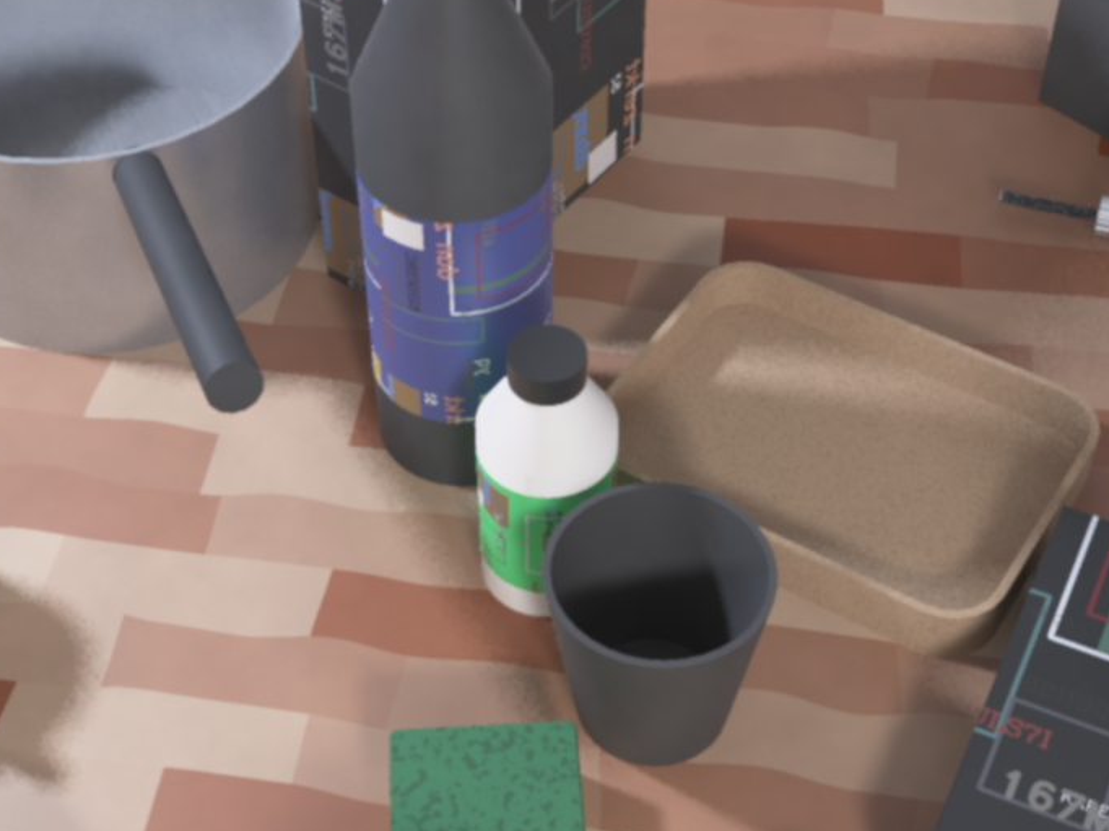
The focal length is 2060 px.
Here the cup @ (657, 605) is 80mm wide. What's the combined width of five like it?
It works out to 400mm.
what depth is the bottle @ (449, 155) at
Seen from the camera, the bottle @ (449, 155) lies at a depth of 743mm.
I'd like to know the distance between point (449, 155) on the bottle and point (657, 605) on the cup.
From point (449, 155) on the bottle to point (657, 605) on the cup it is 195mm.
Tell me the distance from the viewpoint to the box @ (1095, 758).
The distance between the lens and the box @ (1095, 758) is 727mm.
